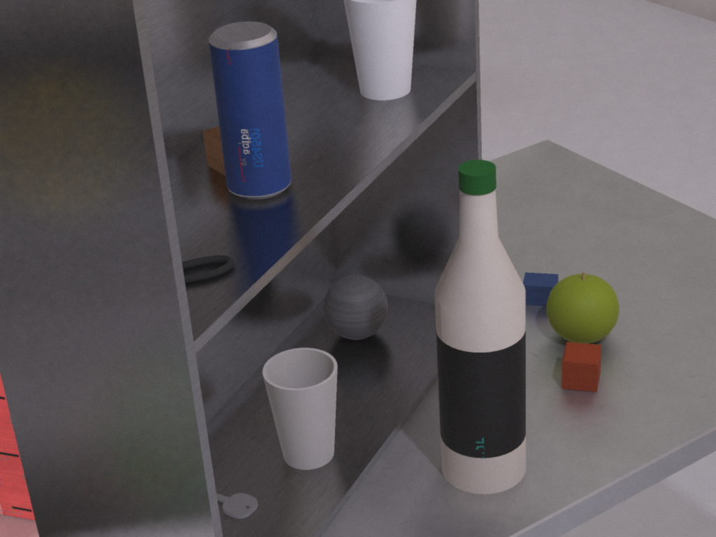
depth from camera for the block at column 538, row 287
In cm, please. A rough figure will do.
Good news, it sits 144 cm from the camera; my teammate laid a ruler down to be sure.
144
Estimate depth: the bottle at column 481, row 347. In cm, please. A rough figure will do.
111
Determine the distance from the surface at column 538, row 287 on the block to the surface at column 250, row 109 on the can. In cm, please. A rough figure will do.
51
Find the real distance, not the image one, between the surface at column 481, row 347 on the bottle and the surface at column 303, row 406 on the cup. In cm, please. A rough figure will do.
17
